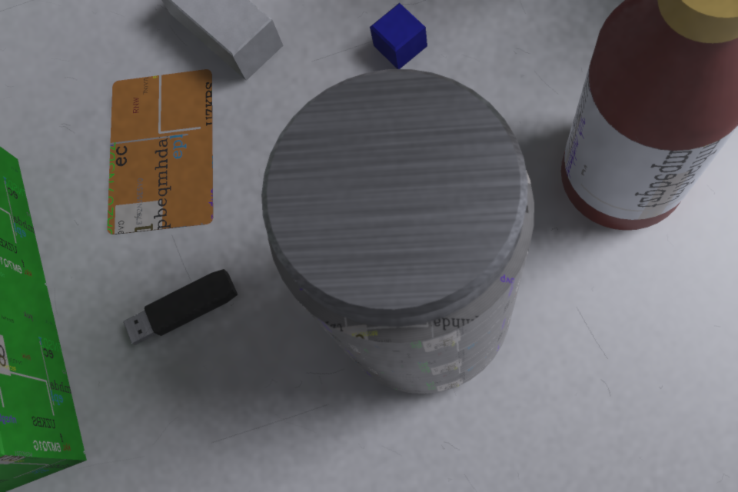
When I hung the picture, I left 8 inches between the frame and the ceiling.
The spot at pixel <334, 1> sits 16 inches from the camera.
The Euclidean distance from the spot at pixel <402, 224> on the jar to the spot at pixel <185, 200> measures 8 inches.
